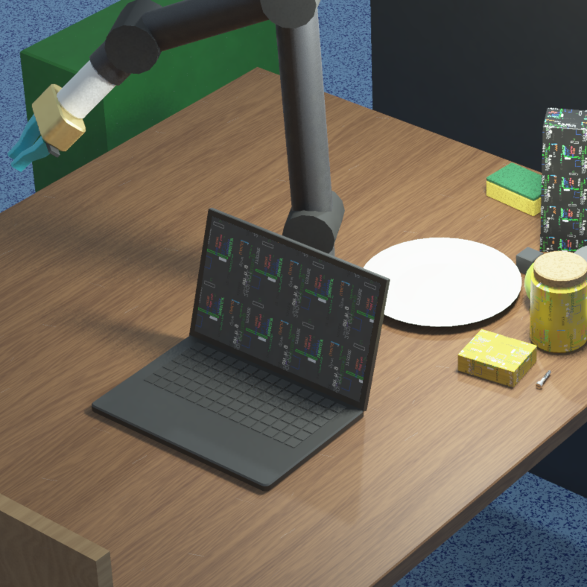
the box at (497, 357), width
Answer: About 0.1 m
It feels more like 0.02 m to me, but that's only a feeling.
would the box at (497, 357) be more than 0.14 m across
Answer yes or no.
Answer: No
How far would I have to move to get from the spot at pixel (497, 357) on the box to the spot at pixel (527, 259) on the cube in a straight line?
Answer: About 0.26 m
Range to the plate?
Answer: About 3.44 m
